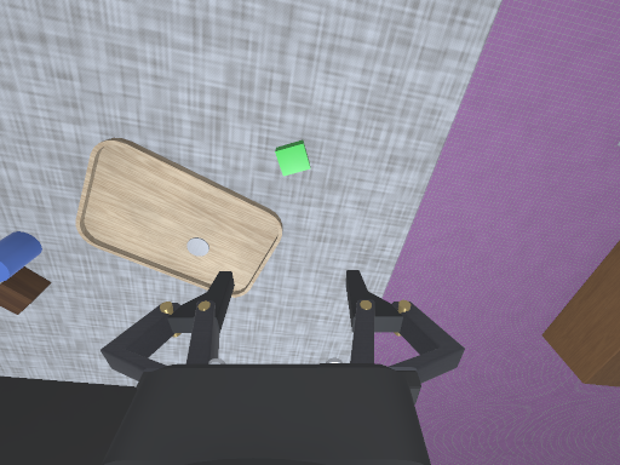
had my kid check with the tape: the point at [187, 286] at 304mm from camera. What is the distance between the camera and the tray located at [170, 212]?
259mm
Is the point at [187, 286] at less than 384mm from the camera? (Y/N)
Y
